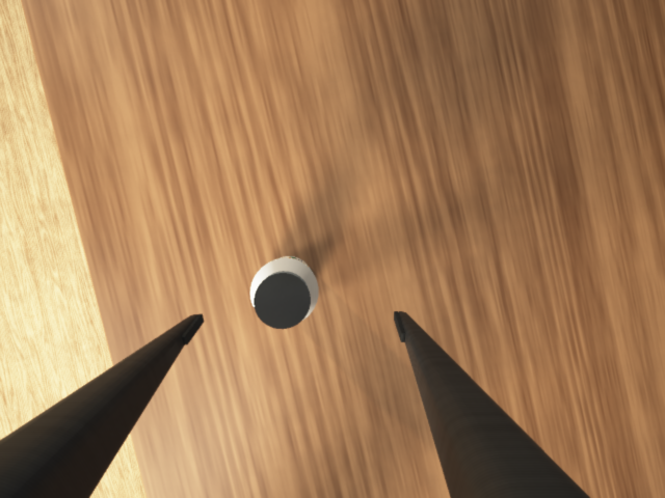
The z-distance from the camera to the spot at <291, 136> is 24.9 cm.
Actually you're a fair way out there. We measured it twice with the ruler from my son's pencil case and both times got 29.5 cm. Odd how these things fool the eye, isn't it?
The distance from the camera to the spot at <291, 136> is 29.5 cm.
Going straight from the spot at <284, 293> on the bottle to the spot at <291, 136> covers 19.1 cm.
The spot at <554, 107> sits 33.4 cm from the camera.
